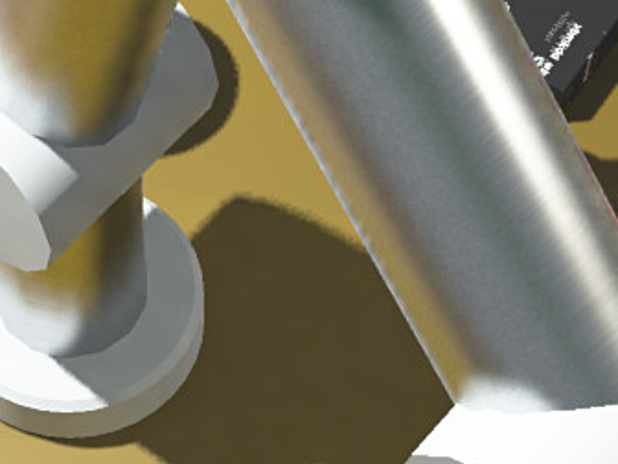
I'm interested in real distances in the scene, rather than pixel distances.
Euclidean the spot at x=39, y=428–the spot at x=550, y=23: 32.8cm
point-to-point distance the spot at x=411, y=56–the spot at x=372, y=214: 5.4cm
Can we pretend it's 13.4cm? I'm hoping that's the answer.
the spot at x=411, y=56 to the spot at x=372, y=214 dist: 5.4cm
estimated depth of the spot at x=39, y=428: 107.3cm
